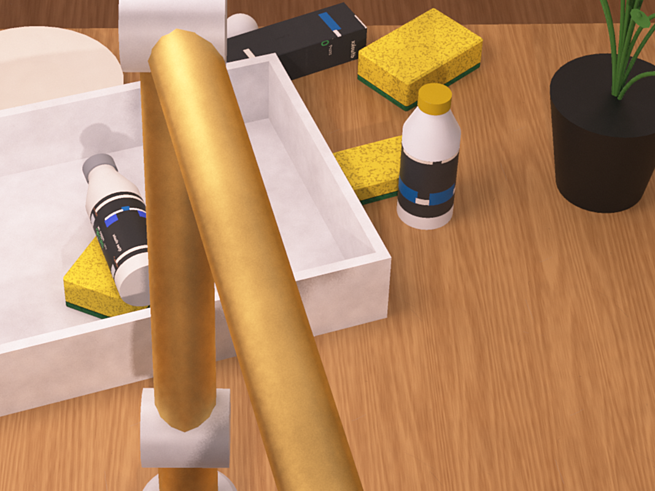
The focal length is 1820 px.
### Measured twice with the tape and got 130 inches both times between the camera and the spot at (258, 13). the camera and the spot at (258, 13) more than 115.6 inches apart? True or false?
true

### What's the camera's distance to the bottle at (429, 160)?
around 71.8 inches

